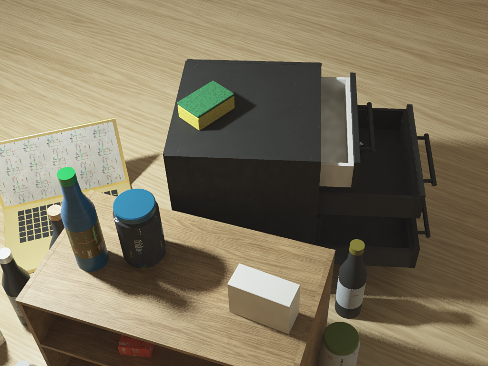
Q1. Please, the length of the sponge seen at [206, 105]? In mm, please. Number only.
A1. 108

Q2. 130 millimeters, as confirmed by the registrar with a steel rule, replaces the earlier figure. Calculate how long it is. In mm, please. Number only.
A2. 130

